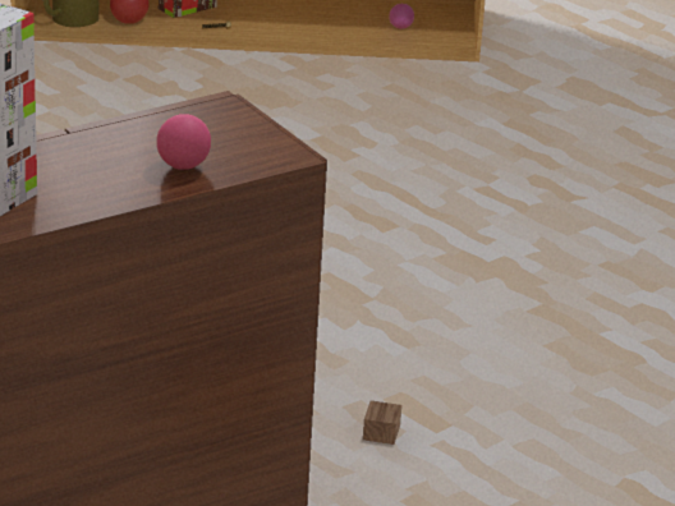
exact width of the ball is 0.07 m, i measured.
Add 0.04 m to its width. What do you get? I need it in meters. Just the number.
0.11
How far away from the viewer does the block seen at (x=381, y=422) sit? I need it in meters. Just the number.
3.53
